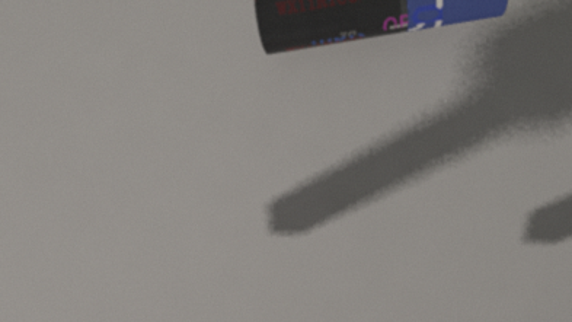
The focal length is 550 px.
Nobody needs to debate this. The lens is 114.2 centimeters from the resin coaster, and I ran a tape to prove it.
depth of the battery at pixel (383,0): 10.9 centimeters
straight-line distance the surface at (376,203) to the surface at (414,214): 1.1 centimeters
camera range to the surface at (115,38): 12.9 centimeters
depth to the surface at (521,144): 13.8 centimeters
